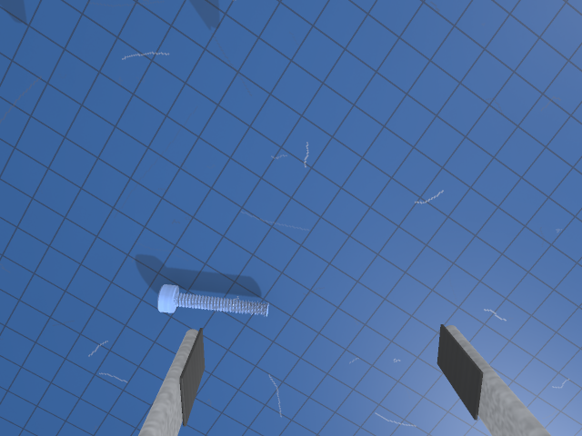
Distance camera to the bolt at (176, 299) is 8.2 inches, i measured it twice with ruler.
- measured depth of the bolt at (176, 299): 8.2 inches.
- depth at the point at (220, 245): 8.4 inches.
